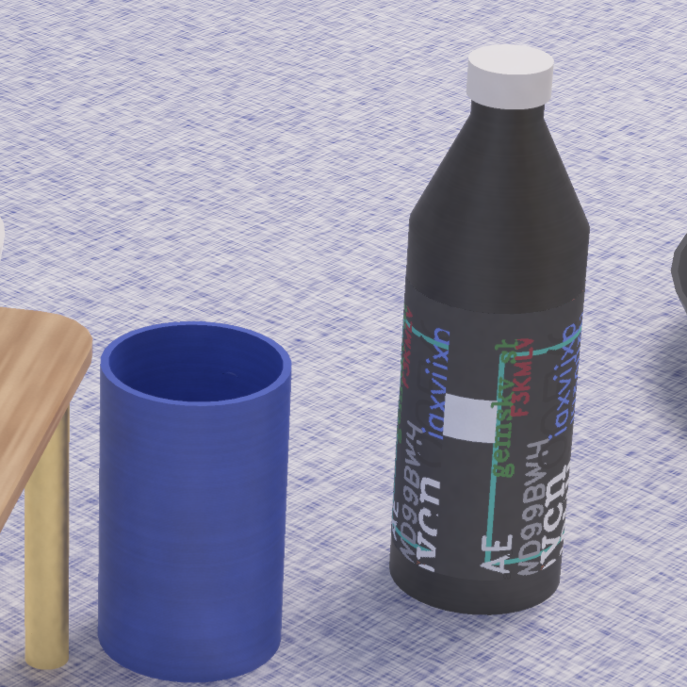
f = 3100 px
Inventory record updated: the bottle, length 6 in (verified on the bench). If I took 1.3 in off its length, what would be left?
That comes to 4.7 in.
